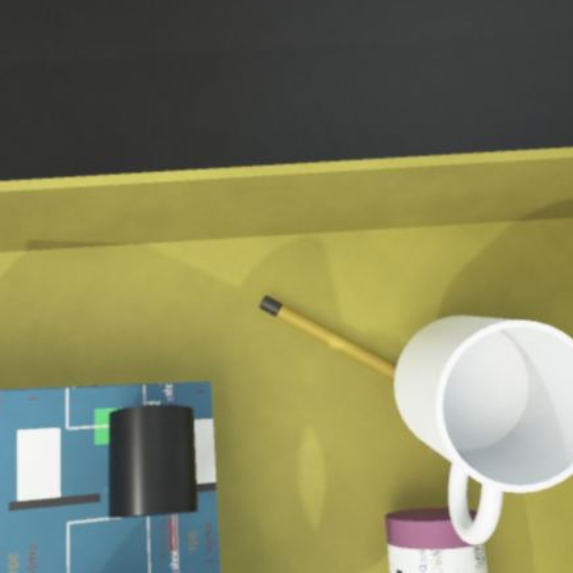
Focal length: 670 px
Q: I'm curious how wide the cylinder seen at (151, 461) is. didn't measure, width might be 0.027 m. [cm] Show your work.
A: Depth ≈ 33.3 cm
Edges: (108, 461), (195, 461)
Size in pixels = 195 - 108 = 87 px
True size = depth · size in pixels / focal length = 33.3 · 87 / 670 = 4.3 cm
